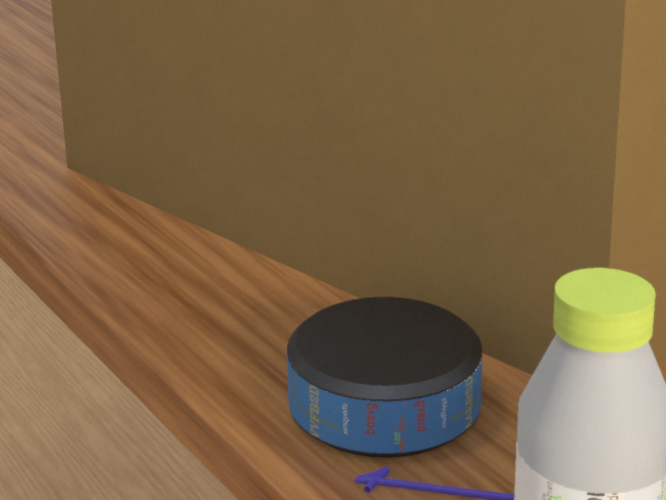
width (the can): 3.2 in
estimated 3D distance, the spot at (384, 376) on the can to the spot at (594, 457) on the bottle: 6.7 in
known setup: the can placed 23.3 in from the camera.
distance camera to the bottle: 16.9 in
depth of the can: 23.3 in
